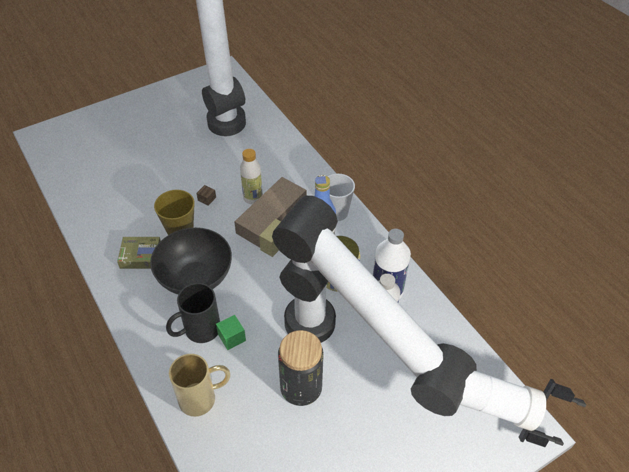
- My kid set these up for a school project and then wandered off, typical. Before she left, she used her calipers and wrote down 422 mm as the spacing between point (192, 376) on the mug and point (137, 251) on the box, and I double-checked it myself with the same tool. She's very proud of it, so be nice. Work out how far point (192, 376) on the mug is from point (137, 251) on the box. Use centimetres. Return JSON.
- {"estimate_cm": 42.2}
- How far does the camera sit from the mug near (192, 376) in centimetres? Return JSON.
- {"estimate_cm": 155.9}
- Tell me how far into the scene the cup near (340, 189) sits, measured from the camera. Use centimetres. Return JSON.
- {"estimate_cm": 191.5}
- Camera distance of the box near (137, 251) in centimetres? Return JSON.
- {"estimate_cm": 180.1}
